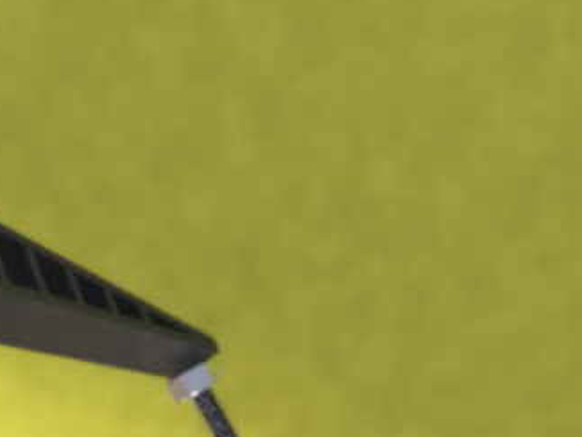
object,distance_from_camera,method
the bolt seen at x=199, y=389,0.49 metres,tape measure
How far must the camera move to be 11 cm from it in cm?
38 cm
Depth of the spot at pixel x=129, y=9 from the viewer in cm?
about 211.9 cm
